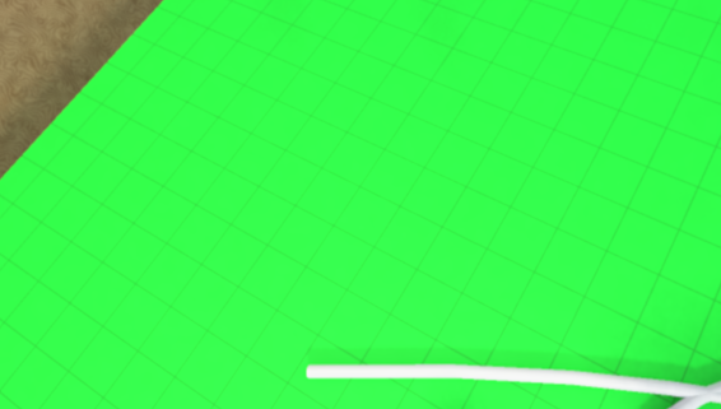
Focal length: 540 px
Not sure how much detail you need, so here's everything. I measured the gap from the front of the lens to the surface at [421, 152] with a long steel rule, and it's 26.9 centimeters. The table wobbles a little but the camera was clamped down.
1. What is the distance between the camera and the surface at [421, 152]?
26.9 centimeters
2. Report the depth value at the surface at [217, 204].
Roughly 28.4 centimeters
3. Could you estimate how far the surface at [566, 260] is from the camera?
Roughly 22.8 centimeters
